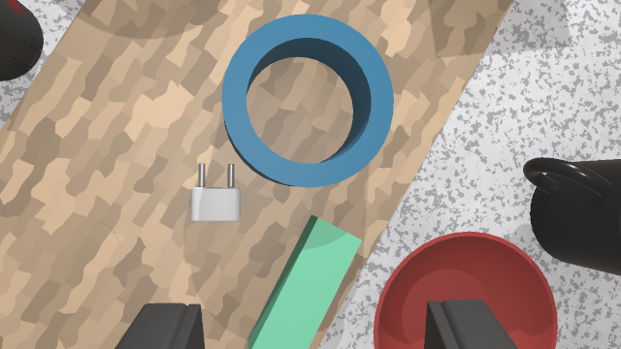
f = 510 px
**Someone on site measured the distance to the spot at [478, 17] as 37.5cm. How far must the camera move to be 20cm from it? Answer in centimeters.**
17.5cm.

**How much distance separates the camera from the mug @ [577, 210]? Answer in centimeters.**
Approx. 32.8cm.

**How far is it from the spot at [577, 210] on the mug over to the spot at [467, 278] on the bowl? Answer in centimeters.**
Approx. 8.8cm.

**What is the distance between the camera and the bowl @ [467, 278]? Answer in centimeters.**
Approx. 36.8cm.

